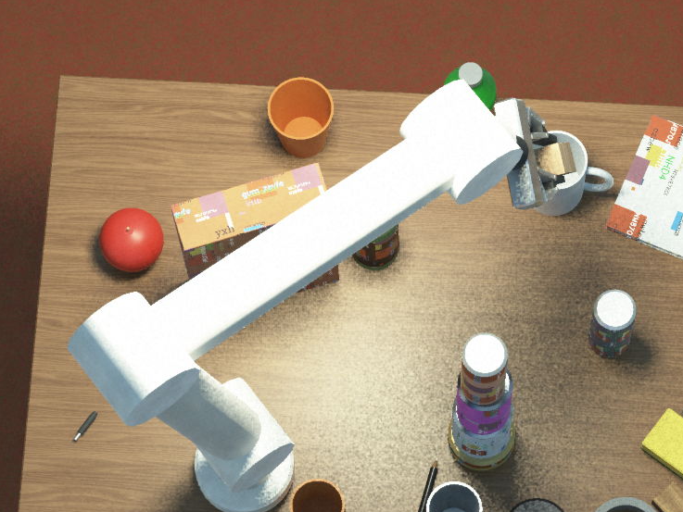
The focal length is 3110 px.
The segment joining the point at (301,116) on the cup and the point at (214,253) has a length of 0.38 m.
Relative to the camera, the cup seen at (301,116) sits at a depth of 4.08 m.
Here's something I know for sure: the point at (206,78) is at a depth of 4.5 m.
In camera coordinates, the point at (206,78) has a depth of 4.5 m.
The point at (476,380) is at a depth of 3.27 m.
